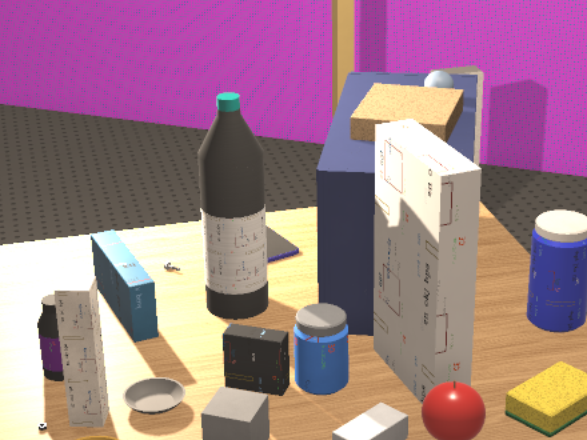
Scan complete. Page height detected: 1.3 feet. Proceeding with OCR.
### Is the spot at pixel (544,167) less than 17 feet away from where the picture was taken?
yes

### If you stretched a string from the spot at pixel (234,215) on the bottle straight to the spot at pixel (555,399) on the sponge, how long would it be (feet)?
1.6 feet

